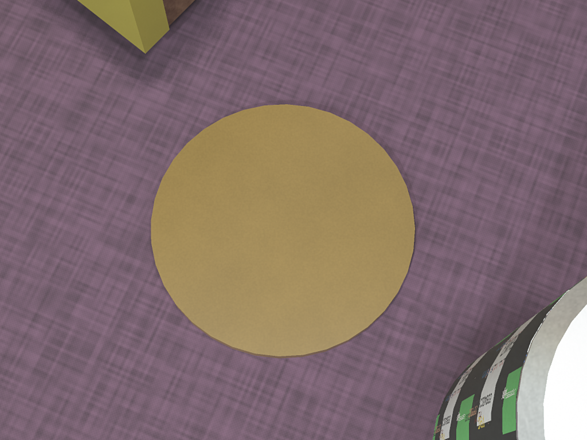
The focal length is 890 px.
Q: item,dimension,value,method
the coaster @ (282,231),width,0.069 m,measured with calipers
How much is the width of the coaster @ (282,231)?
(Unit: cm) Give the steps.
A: Actual size = 6.9 cm (as stated)
So the width is 6.9 cm.
